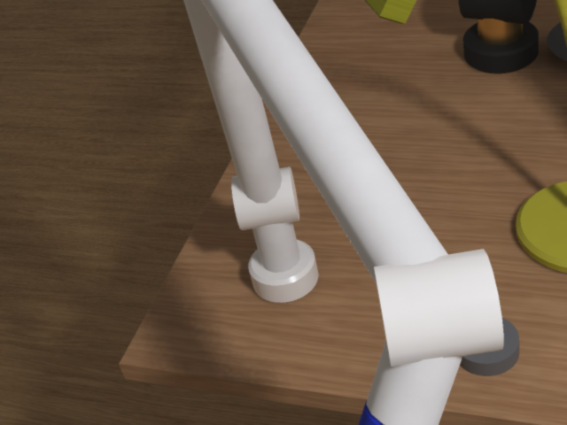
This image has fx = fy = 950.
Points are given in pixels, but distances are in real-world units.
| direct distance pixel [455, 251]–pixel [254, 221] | 0.241 m. |
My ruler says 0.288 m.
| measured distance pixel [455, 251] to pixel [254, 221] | 0.288 m. |
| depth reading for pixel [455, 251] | 1.281 m. |
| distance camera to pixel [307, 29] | 1.801 m. |
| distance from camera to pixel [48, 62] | 4.114 m. |
